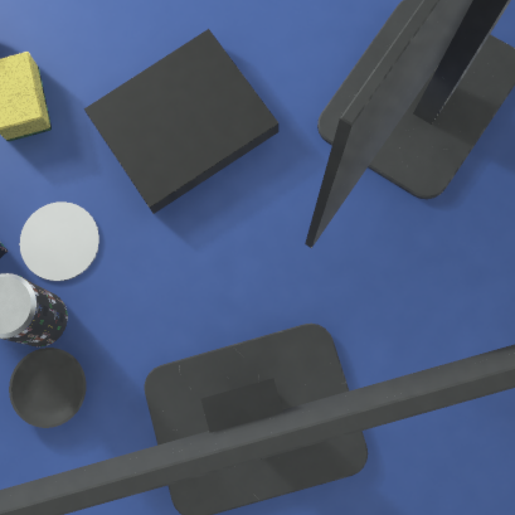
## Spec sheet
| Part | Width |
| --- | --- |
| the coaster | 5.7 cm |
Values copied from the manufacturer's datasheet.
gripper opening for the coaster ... 5.7 cm
